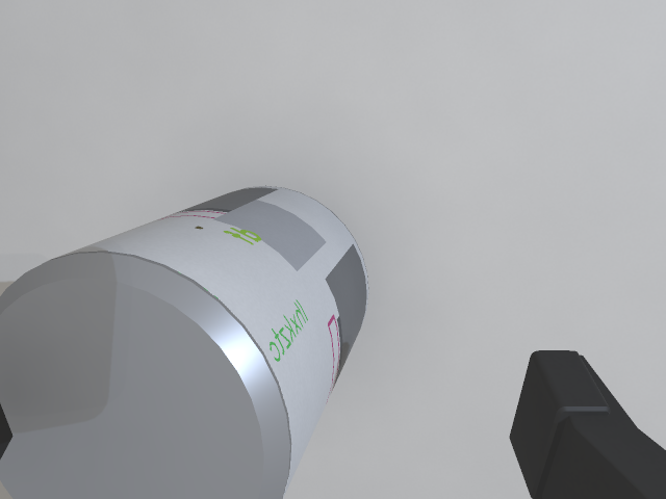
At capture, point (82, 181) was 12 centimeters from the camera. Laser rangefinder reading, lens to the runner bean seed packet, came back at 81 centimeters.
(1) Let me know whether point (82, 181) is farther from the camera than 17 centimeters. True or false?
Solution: False
